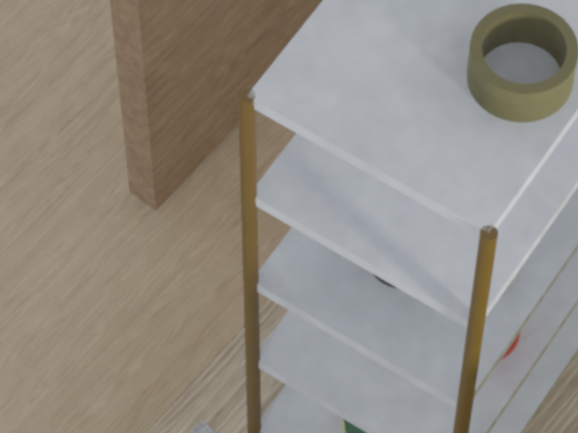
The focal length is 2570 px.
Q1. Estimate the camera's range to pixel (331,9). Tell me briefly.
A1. 2.37 m, roughly.

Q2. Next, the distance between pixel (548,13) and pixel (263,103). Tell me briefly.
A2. Somewhere around 0.27 m.

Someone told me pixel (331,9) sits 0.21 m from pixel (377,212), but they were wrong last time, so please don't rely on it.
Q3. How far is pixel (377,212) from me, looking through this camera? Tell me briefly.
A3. Close to 2.47 m.

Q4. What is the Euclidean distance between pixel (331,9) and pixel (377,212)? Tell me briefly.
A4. roughly 0.22 m

